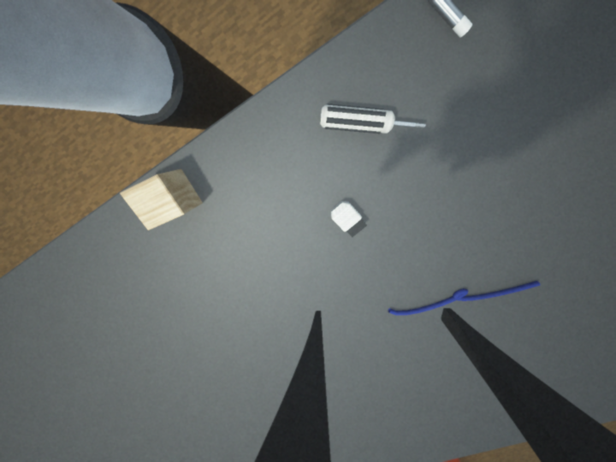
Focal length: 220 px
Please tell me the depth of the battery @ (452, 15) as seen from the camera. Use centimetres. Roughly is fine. roughly 18 centimeters
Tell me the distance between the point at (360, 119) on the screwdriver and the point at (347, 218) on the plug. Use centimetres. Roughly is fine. roughly 10 centimeters
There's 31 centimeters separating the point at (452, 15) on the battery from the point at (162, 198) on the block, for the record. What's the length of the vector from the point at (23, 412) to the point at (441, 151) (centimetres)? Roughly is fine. roughly 88 centimeters
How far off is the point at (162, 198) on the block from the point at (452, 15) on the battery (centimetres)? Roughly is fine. 31 centimeters
